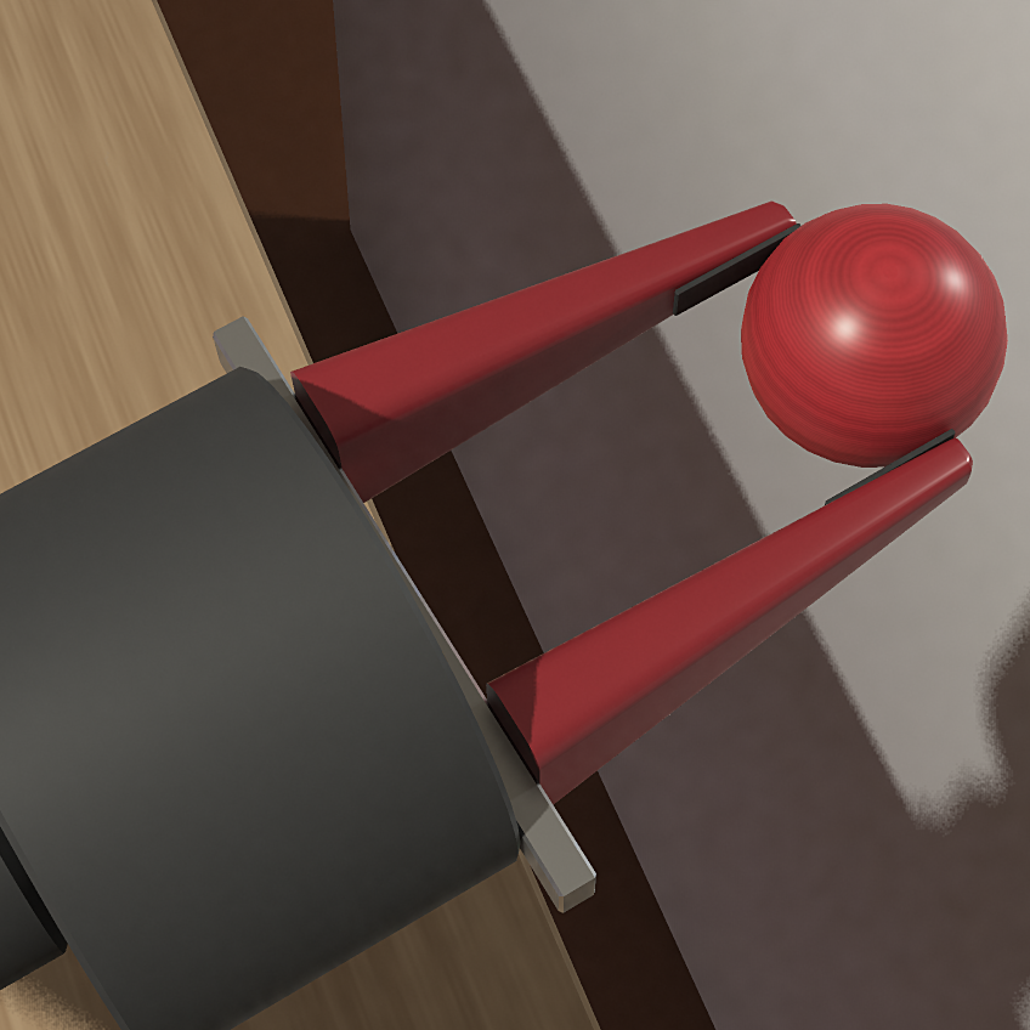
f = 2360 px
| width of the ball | 39 millimeters |
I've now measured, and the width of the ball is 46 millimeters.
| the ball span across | 46 millimeters |
